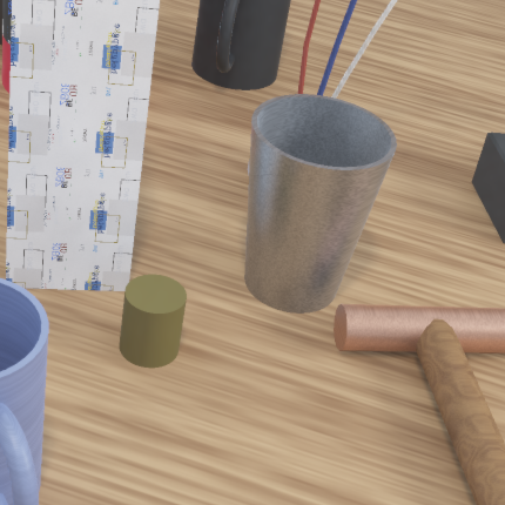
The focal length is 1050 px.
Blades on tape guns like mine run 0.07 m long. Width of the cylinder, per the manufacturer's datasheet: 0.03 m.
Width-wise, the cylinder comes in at 0.03 m.
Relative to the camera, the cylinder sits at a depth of 0.52 m.
